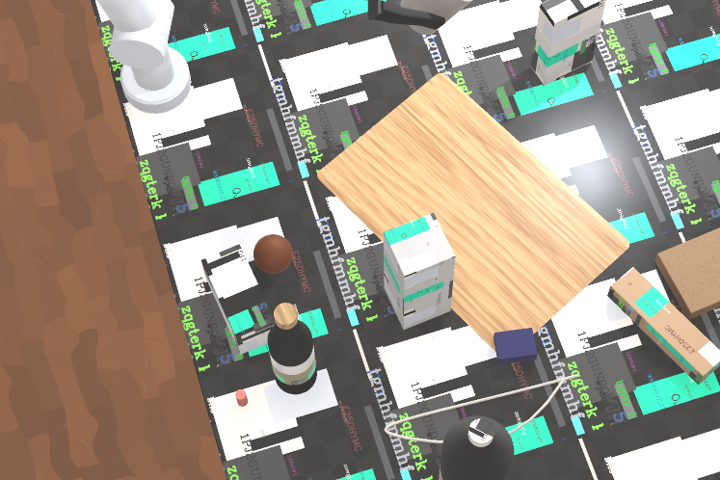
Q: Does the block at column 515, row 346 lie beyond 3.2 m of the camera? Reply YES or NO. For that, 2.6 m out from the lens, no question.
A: NO
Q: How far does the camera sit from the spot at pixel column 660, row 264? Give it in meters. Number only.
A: 2.7
